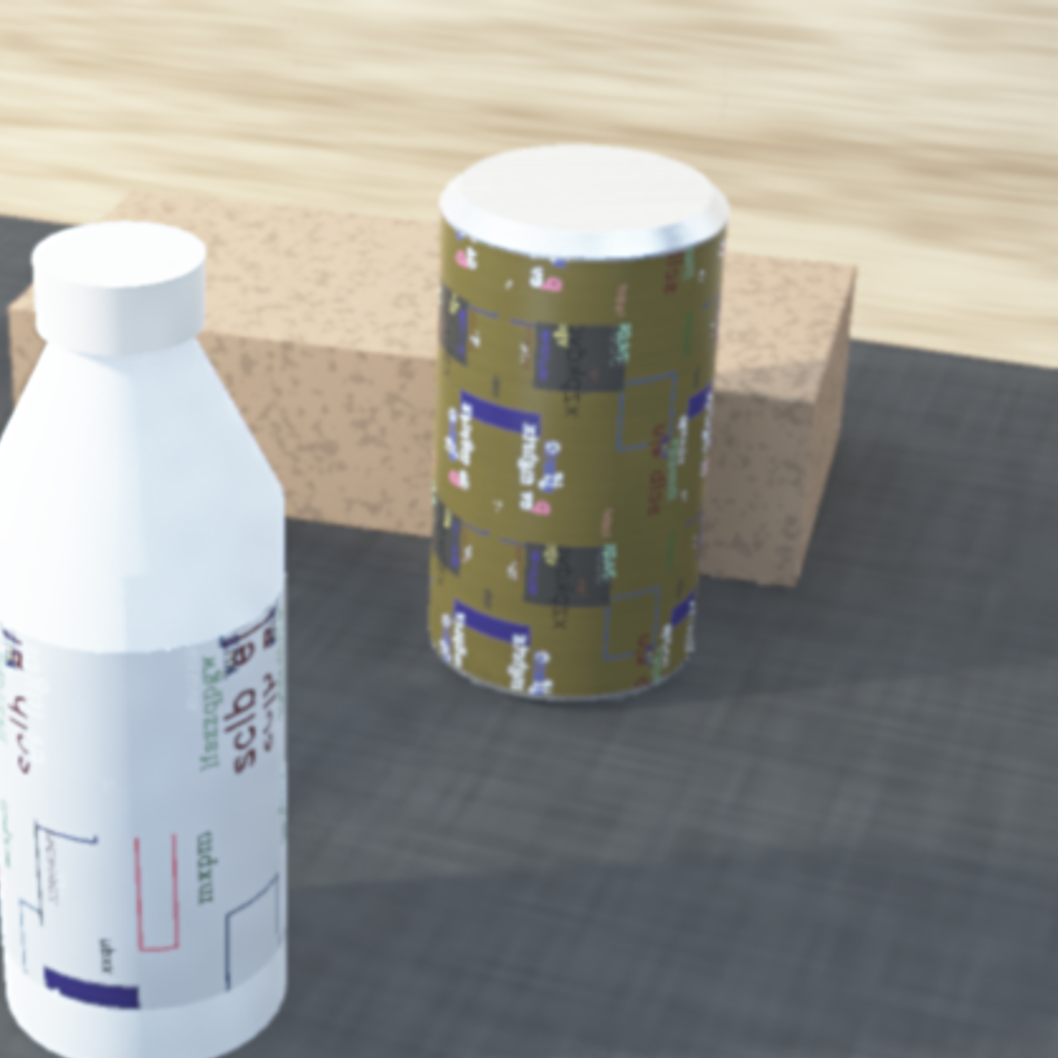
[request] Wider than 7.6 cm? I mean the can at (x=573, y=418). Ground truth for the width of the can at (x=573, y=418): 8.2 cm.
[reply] Yes
